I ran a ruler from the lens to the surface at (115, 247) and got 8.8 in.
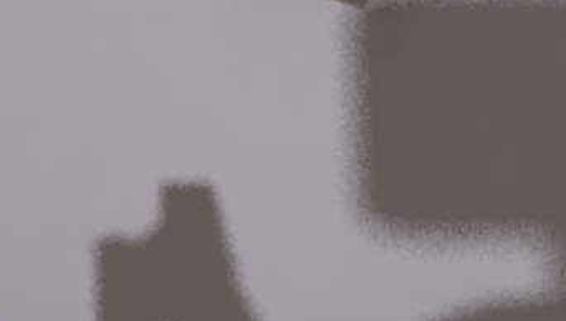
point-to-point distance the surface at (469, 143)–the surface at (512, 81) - 0.6 in
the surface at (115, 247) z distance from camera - 8.8 in
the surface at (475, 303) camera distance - 8.7 in
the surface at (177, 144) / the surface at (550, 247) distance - 3 in
